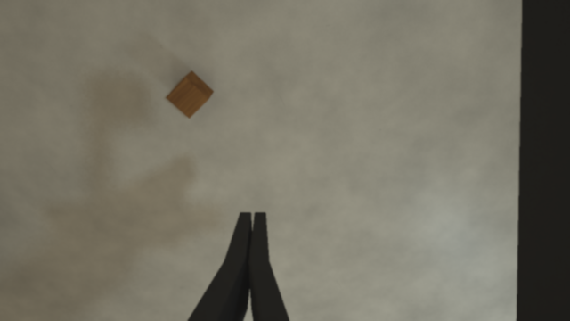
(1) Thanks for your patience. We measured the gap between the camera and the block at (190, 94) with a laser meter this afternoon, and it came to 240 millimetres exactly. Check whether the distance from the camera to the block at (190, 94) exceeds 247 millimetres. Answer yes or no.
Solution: no
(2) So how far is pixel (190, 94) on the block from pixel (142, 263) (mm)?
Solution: about 195 millimetres
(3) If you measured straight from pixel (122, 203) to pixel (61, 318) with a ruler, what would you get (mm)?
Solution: about 184 millimetres
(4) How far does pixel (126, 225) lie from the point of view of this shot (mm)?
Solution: about 319 millimetres
